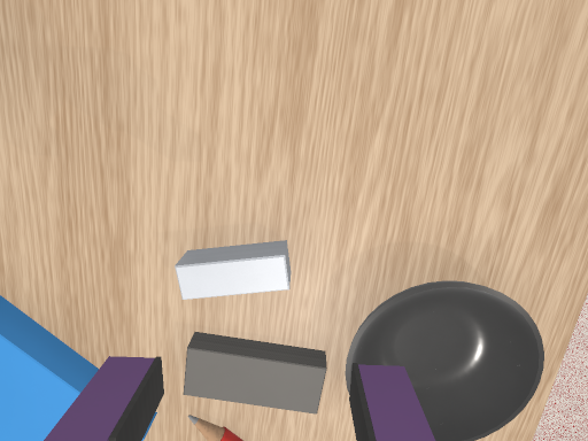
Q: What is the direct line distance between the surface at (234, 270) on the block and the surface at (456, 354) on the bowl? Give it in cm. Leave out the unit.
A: 15.8
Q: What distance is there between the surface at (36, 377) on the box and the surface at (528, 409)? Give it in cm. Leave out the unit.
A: 33.2
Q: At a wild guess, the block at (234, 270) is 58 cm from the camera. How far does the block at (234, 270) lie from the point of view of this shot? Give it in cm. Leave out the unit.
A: 20.7
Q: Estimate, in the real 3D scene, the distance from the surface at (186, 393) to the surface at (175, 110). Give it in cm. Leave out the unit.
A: 17.8
